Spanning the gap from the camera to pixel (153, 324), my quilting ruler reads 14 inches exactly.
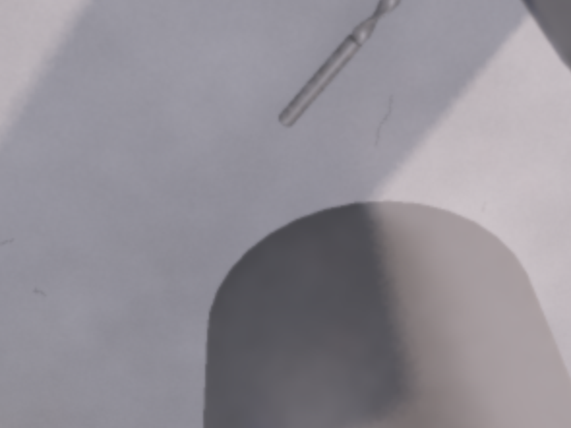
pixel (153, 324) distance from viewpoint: 14 inches
